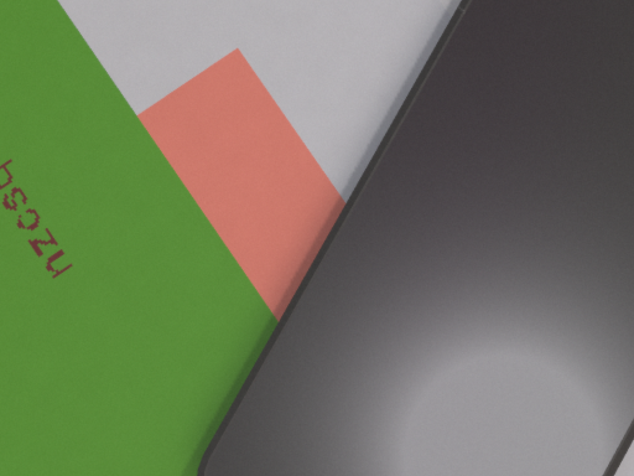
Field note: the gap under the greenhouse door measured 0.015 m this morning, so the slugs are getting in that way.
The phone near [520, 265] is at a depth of 0.47 m.
